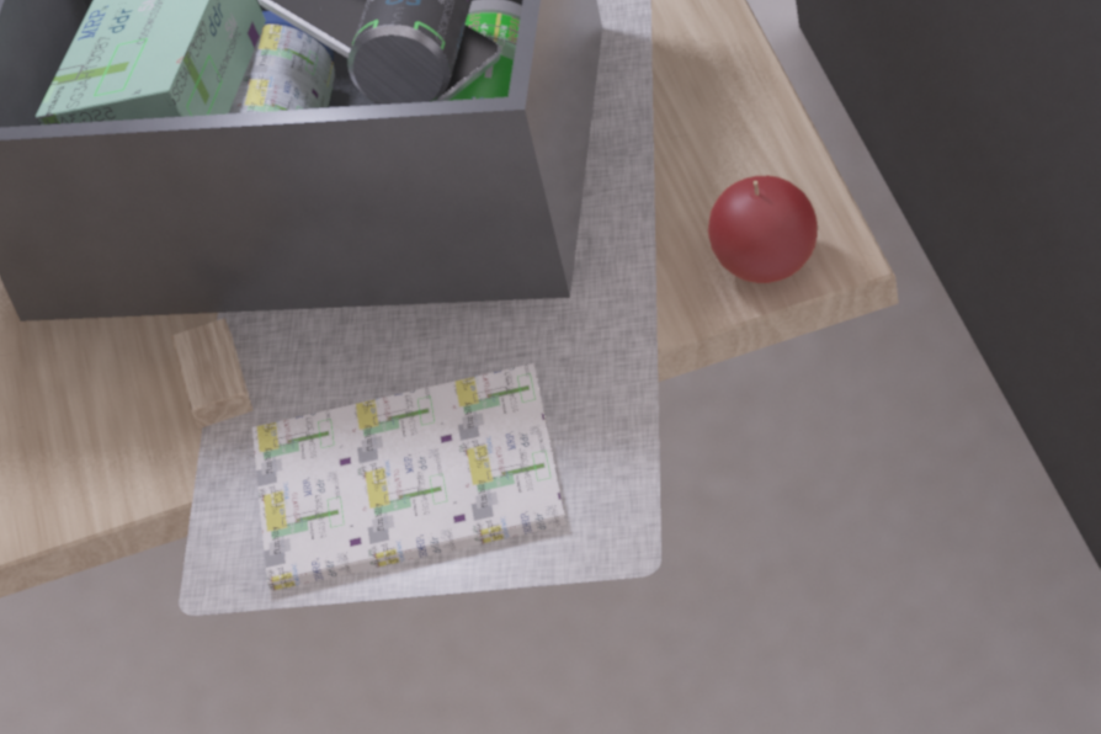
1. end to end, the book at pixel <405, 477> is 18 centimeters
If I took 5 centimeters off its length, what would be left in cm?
13 centimeters
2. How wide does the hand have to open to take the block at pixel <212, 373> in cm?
4 centimeters
